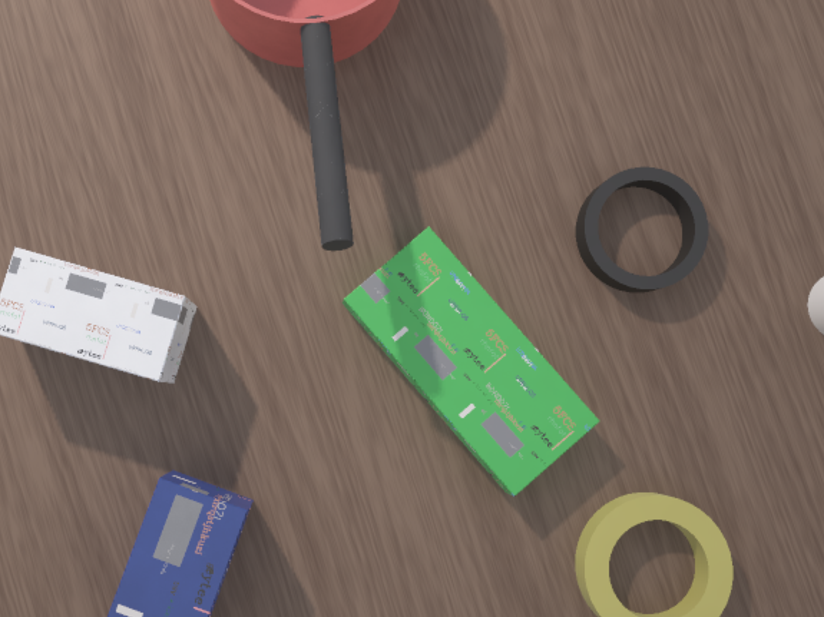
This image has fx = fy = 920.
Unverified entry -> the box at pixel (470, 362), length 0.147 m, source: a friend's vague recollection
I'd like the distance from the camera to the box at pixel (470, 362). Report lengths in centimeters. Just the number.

70

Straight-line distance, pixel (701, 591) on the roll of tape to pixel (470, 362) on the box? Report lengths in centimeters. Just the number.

24.8

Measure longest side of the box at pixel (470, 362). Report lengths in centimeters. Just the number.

19.7

